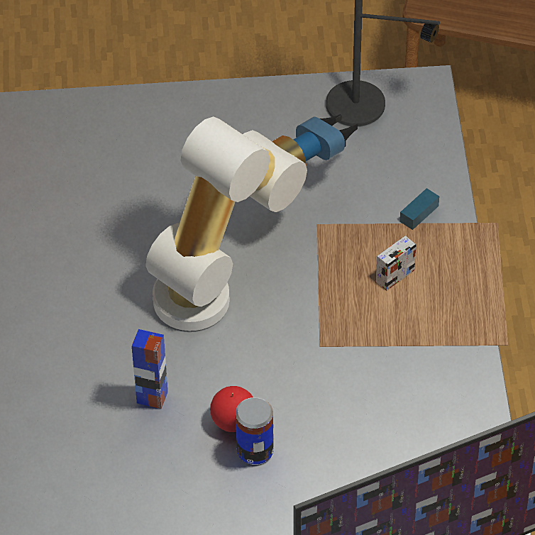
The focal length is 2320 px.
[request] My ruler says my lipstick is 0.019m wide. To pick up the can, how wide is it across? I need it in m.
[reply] 0.06m.
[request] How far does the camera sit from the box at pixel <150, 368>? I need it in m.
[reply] 4.13m.
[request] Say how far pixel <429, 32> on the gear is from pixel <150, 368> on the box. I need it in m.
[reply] 0.85m.
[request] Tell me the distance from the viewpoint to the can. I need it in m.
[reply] 4.05m.
